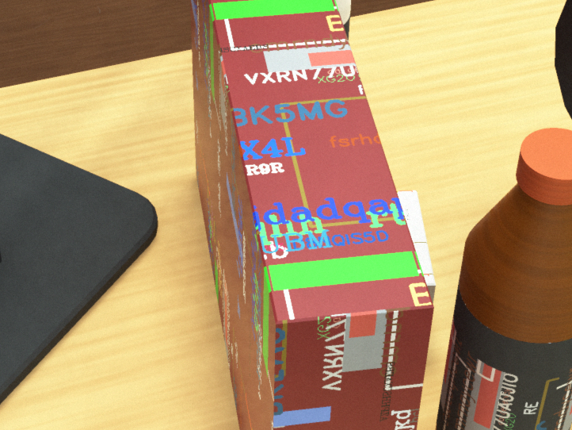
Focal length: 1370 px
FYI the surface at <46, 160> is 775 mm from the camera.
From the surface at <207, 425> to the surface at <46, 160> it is 204 mm.
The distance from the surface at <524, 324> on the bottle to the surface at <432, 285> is 110 mm.
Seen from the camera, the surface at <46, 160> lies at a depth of 775 mm.
